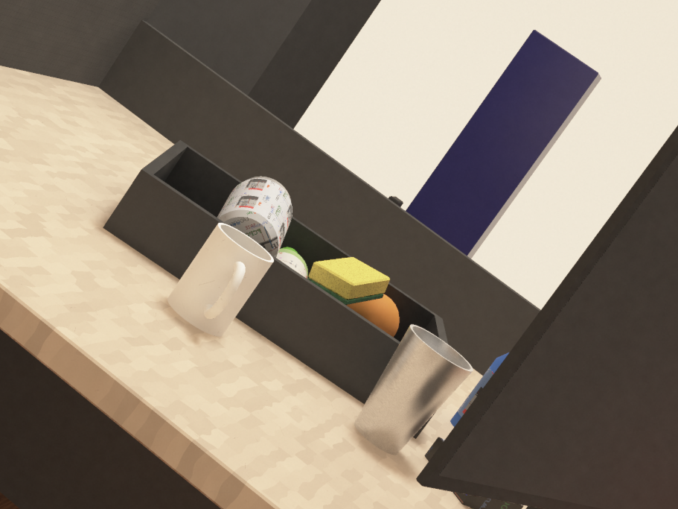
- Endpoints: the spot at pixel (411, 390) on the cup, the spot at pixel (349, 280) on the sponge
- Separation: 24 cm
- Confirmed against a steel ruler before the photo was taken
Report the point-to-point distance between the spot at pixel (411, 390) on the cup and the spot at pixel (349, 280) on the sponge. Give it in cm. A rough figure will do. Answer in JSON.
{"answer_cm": 24}

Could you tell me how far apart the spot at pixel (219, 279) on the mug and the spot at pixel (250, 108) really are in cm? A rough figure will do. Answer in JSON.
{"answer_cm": 81}

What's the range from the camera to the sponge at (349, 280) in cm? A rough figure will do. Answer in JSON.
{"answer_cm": 156}

